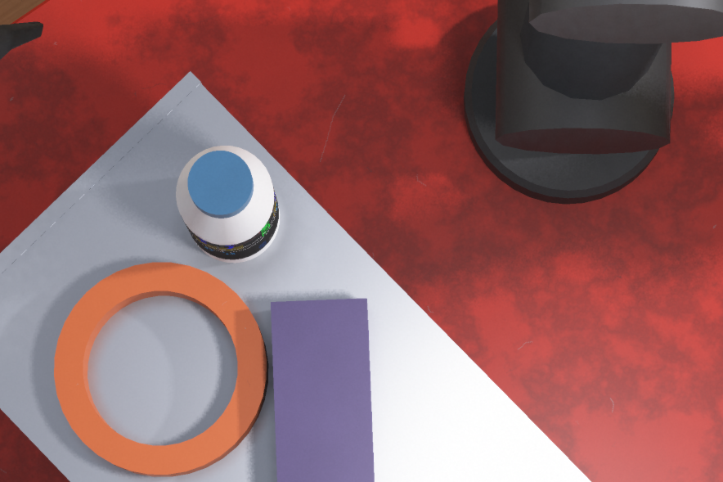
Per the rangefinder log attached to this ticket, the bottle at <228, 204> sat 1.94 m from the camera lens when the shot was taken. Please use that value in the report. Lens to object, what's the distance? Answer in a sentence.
It's 1.94 m away.
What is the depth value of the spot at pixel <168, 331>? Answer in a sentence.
The depth is 2.1 m.
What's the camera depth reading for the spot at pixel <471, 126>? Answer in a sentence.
It's 2.48 m away.
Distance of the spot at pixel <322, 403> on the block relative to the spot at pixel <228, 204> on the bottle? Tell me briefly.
0.17 m
